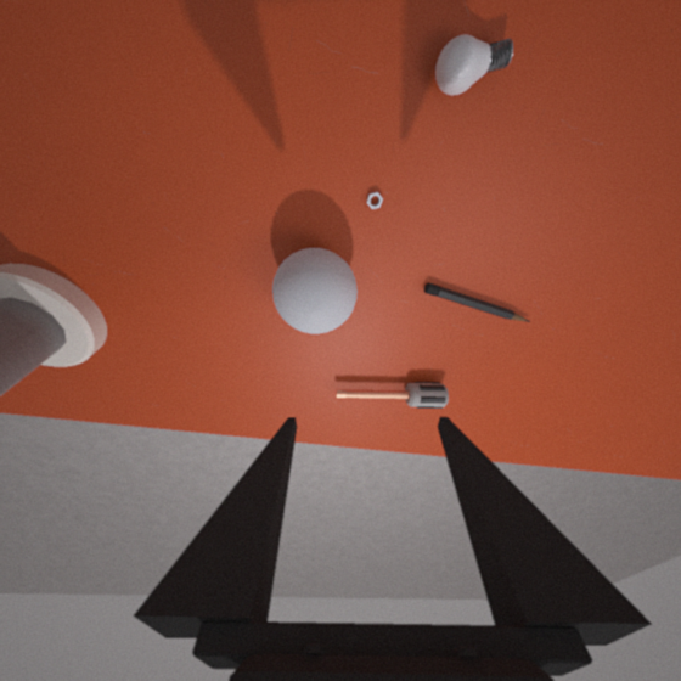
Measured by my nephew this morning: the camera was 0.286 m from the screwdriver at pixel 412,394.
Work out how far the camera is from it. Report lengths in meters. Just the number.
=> 0.286
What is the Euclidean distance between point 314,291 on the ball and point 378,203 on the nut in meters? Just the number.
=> 0.082
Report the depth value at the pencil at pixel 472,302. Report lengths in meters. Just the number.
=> 0.241
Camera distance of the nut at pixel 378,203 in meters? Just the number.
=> 0.198
